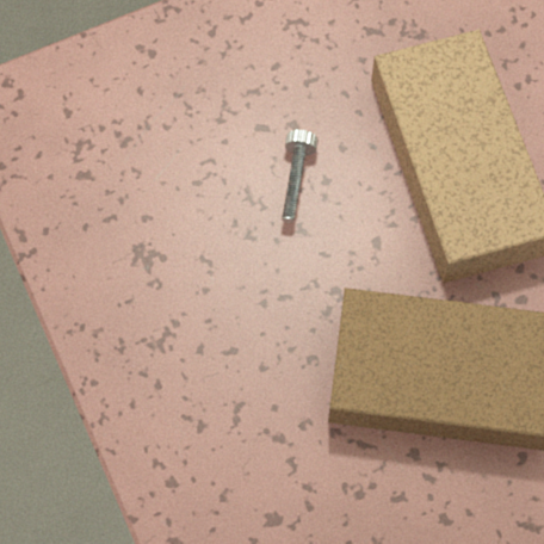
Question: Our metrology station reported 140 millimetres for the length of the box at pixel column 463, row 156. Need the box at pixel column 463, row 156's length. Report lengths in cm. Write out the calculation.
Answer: Physical size = 14.0 cm, as given
There's nothing to calculate: the length is 14.0 cm.
